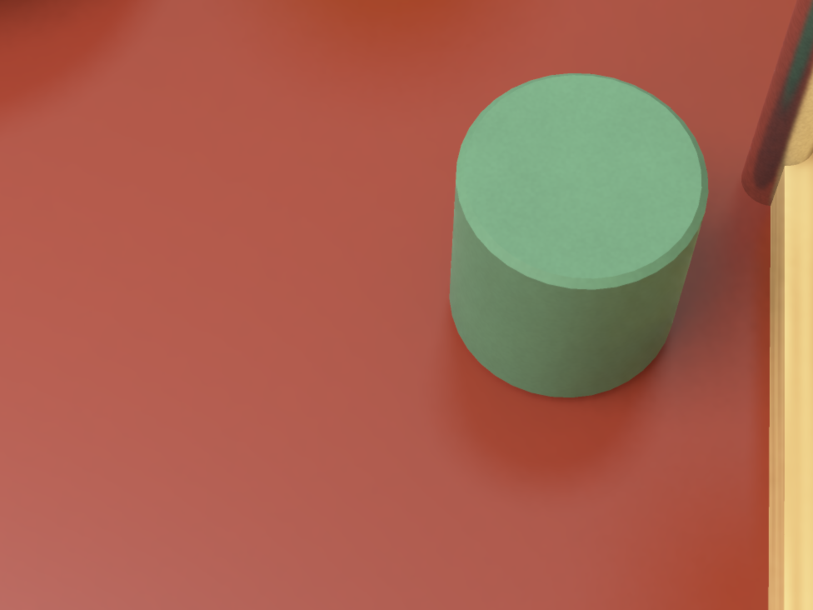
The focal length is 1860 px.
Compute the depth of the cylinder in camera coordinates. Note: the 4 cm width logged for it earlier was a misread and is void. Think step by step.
Actual span ~ 3.7 cm
Edges: (453, 228), (695, 242)
Span in the image = sqrt((695 - 453)**2 + (242 - 228)**2) = 242 px
Depth = focal length * actual span / span in the image = 1860 * 3.7 / 242 = 28.4 cm
